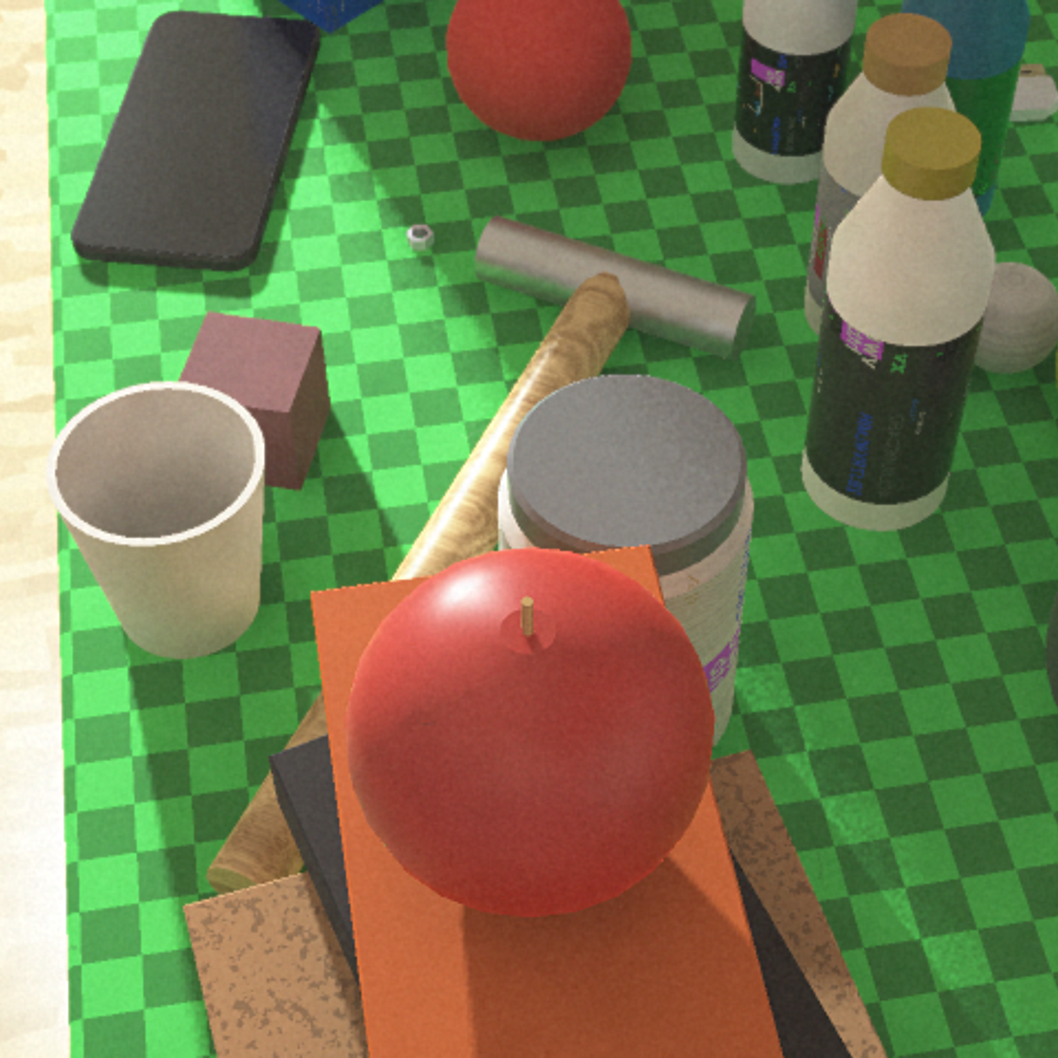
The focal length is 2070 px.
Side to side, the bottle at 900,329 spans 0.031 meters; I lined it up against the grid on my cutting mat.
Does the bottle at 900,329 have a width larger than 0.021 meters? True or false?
true
